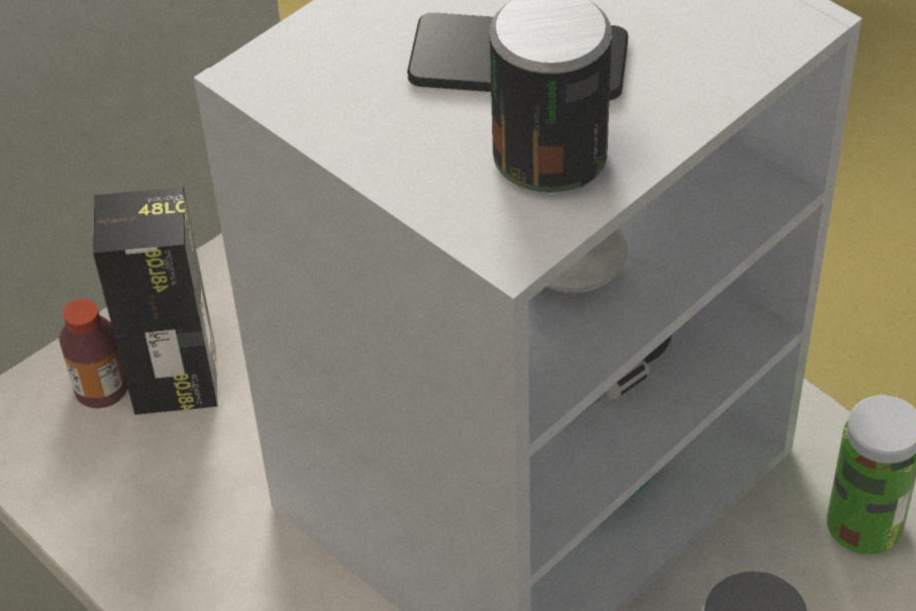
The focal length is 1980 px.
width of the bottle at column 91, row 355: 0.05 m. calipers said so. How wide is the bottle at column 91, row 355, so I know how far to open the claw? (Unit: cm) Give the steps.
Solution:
Real size = 5.0 cm (given)
Answer: 5.0 cm
